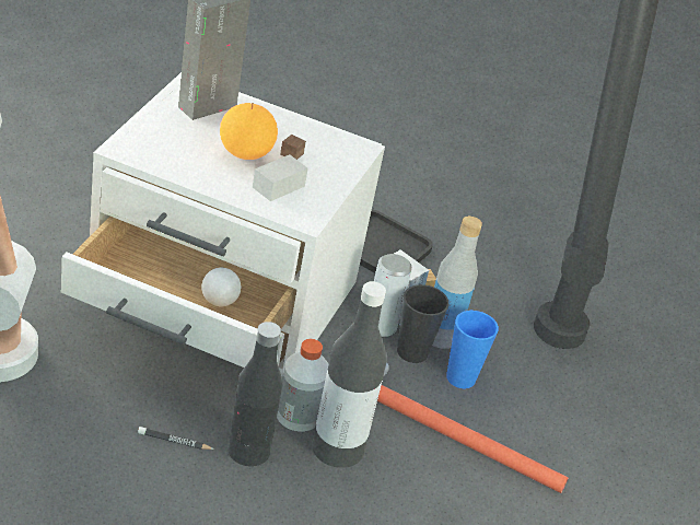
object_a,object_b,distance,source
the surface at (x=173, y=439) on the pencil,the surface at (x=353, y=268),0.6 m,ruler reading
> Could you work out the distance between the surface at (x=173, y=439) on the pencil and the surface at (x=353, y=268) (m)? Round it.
0.6 m
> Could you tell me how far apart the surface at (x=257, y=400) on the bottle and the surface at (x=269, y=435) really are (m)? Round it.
0.1 m
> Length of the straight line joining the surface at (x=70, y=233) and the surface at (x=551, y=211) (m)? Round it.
1.2 m
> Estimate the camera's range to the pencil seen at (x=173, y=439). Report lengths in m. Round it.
2.5 m
